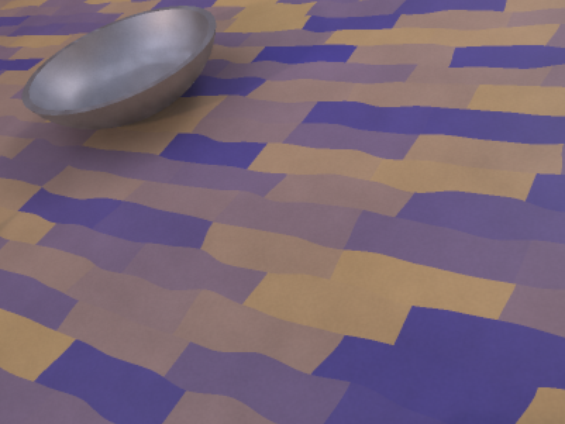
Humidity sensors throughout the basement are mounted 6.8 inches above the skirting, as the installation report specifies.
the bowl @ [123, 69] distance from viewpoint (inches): 11.3
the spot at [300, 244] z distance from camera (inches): 6.9
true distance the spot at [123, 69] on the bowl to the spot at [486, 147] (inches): 6.7
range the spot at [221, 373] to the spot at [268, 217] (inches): 2.1
